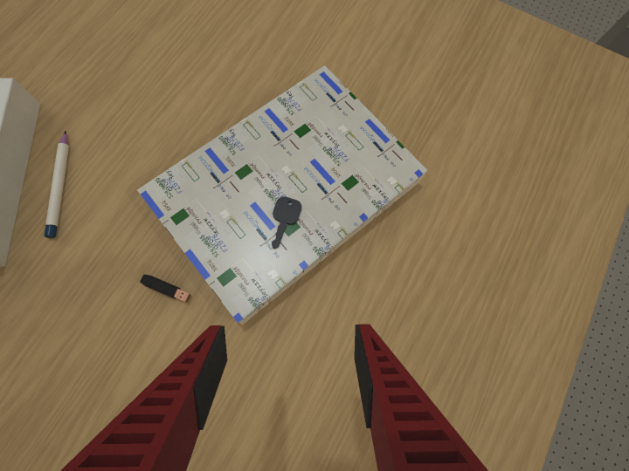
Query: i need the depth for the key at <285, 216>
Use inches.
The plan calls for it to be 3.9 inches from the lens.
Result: 13.4
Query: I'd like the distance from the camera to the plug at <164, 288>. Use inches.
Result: 13.4
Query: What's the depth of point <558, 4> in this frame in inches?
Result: 60
